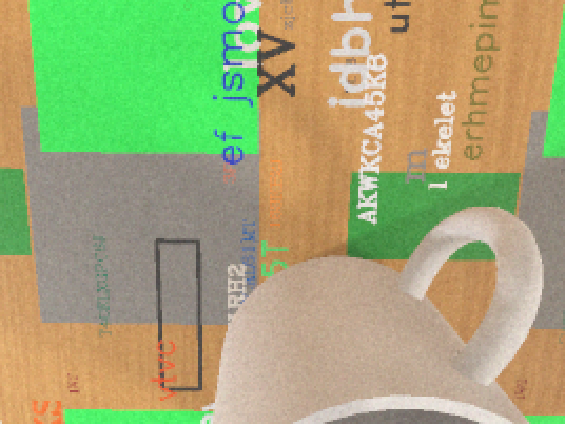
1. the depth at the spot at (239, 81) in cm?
Roughly 22.2 cm from the viewpoint.
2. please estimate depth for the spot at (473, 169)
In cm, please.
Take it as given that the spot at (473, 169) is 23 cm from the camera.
The camera is 23 cm from the spot at (473, 169).
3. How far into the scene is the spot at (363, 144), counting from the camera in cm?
22.7 cm from the camera.
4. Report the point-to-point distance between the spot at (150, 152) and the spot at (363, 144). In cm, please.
Straight line: 7.5 cm.
